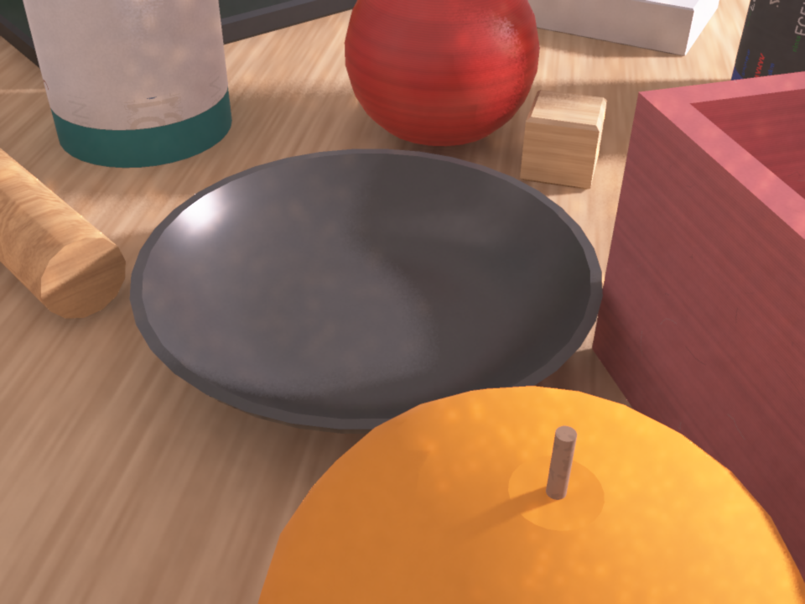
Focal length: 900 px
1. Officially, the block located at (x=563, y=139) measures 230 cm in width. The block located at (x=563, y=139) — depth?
Approximately 30.1 cm.
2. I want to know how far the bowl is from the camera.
Approximately 26 cm.
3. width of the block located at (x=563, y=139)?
230 cm can't be right. It looks like about 2.5 cm.
